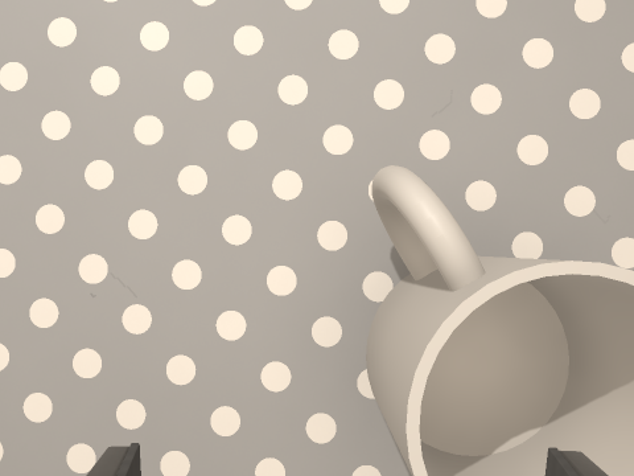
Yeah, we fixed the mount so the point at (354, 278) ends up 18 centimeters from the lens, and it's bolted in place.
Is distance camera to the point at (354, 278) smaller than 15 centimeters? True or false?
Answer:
false
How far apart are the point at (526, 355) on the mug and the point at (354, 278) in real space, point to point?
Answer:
5.3 centimeters
